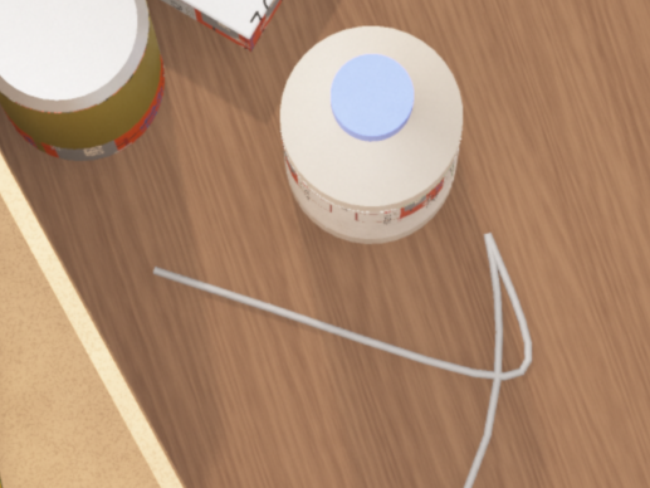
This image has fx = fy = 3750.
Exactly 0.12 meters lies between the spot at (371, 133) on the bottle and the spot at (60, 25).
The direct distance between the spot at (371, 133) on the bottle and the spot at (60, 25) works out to 0.12 meters.
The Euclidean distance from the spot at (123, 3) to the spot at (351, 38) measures 0.08 meters.
